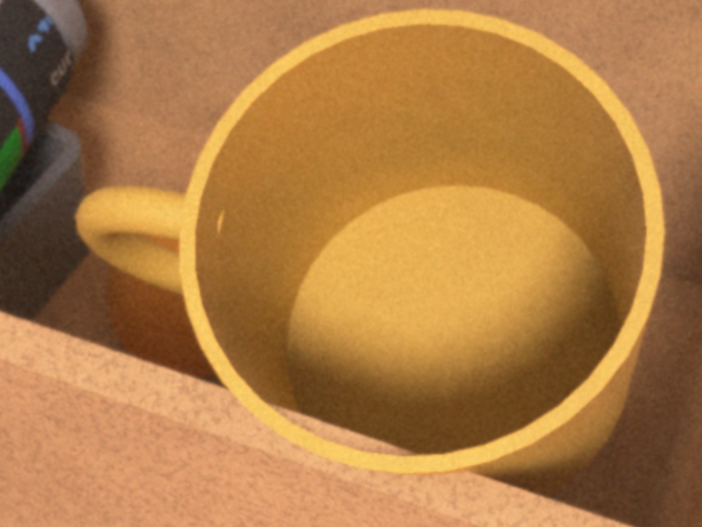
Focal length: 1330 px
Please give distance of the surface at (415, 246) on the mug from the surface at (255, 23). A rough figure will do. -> 0.2 m
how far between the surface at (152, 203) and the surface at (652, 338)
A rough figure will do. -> 0.3 m
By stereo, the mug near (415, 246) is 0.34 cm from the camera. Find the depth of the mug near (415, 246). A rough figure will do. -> That 0.34 cm doesn't fit this picture. I'd estimate 0.34 m.
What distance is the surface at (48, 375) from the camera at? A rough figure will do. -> 0.24 m
